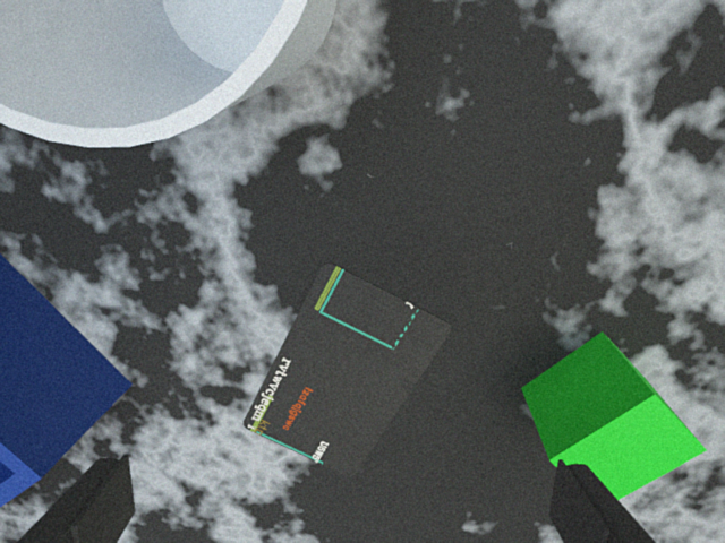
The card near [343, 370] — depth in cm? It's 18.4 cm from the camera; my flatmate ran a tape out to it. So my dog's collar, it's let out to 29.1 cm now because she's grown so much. 18.4
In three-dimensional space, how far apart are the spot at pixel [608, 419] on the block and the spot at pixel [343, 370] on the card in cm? 9.3
